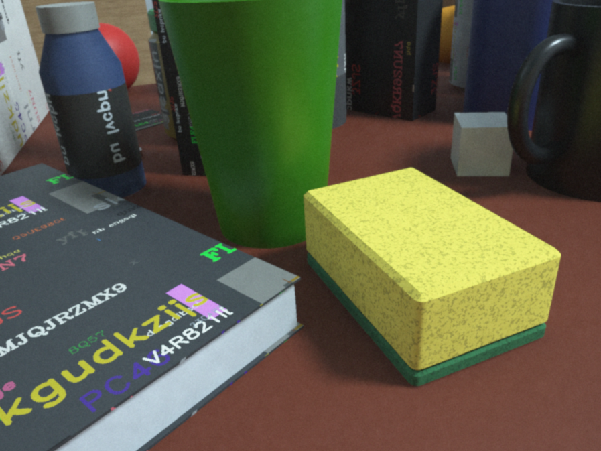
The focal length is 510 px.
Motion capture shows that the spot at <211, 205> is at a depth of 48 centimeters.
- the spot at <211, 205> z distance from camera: 48 centimeters
